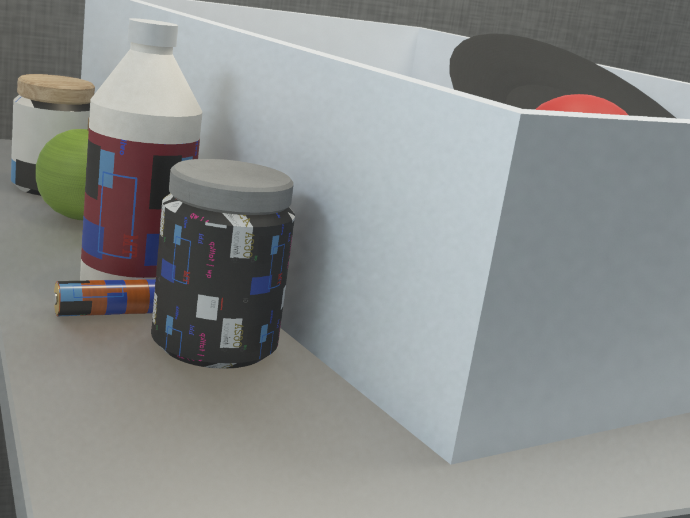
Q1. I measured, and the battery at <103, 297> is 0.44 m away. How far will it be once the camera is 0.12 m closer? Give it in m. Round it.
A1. 0.32 m

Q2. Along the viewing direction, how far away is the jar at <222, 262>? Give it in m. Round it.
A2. 0.39 m

